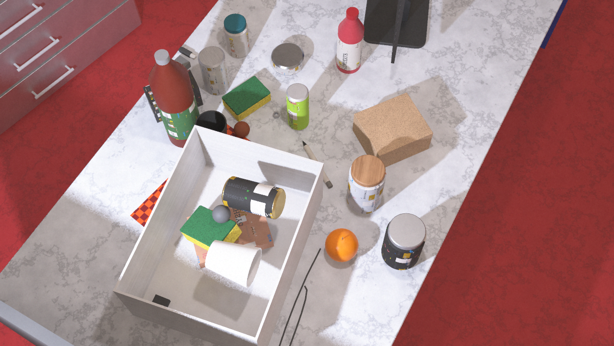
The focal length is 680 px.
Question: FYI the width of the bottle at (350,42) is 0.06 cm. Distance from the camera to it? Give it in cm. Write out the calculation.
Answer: 0.06 cm can't be right, so I'll go by the picture.
Actual span ≈ 6.2 cm
Edge pixels: (337, 39), (362, 41)
Span in the image = √((362 - 337)² + (41 - 39)²) = 25 px
Depth = focal length × actual span / span in the image = 680 × 6.2 / 25 = 168.6 cm
